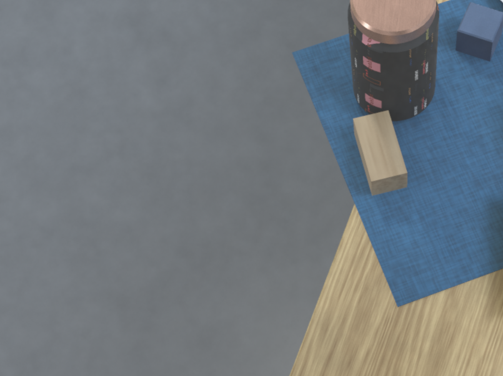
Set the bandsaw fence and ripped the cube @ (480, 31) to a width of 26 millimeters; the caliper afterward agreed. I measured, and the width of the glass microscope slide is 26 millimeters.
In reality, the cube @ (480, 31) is 26 millimeters wide.
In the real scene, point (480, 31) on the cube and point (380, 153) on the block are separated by 105 millimeters, point to point.
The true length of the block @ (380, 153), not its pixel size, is 49 millimeters.
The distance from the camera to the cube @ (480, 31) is 695 millimeters.
